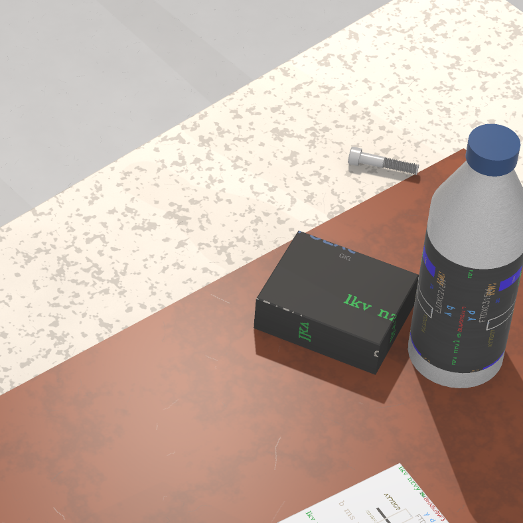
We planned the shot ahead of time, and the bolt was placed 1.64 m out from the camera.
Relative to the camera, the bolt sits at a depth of 1.64 m.
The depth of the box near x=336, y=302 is 1.52 m.
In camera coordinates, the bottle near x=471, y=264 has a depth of 1.42 m.
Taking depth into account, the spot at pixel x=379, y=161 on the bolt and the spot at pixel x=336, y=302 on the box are 0.16 m apart.
